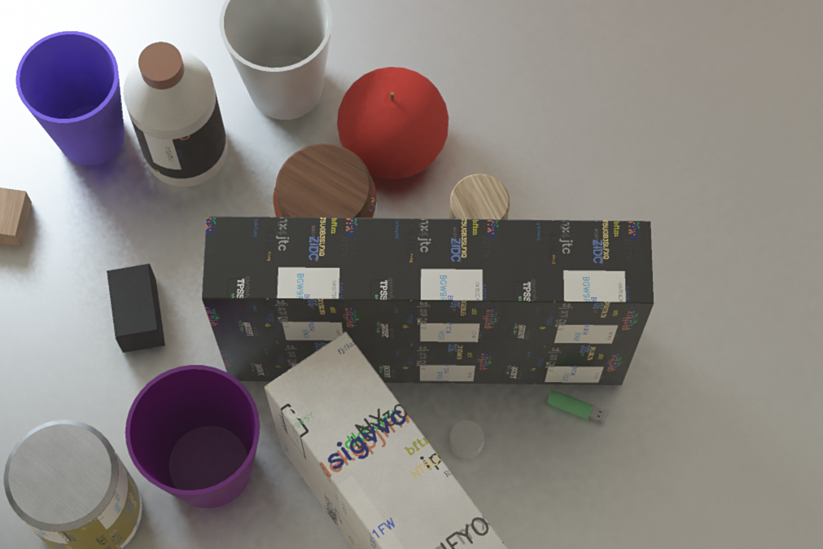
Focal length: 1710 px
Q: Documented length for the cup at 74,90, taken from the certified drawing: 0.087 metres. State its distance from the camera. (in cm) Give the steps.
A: Real size ≈ 8.7 cm, as given
Endpoints: (38, 40), (122, 144)
Size in the image = √((122 − 38)² + (144 − 40)²) = 134 px
Depth = focal length × real size ÷ size in the image = 1710 × 8.7 ÷ 134 = 111.0 cm
